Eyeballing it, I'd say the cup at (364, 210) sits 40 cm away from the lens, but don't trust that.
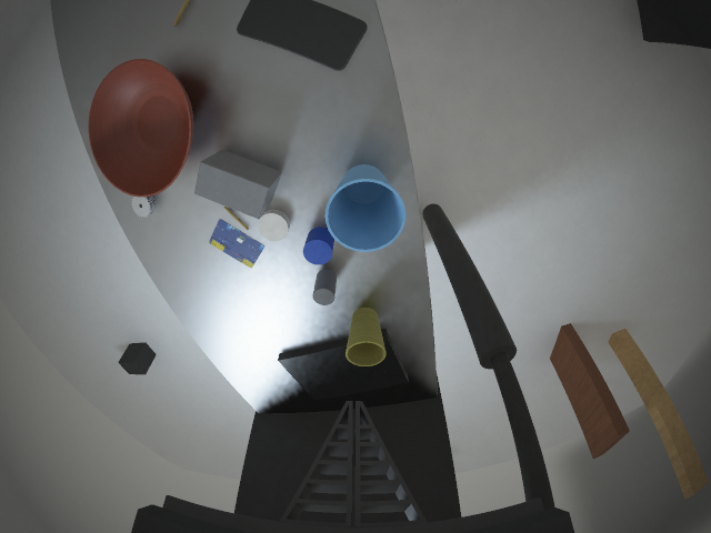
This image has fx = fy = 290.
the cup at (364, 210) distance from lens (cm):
39.1
